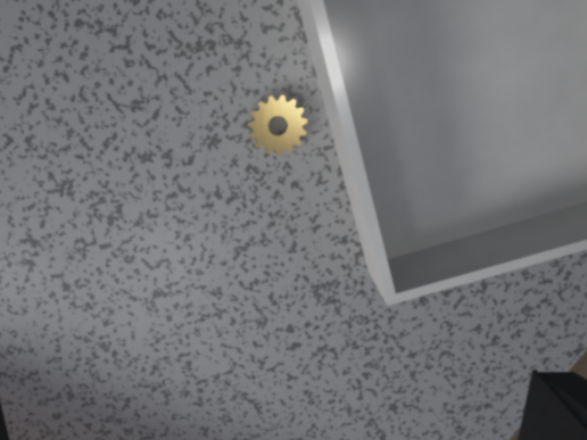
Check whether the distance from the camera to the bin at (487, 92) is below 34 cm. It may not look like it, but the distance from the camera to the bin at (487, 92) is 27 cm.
Yes.
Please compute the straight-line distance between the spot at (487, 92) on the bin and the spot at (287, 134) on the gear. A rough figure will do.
11 cm.
